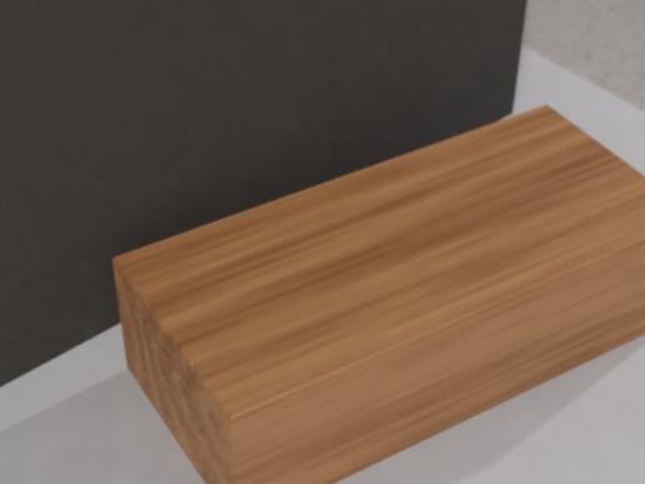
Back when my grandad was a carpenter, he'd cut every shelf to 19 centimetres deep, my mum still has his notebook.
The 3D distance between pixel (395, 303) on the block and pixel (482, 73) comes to 12 centimetres.
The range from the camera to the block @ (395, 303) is 25 centimetres.
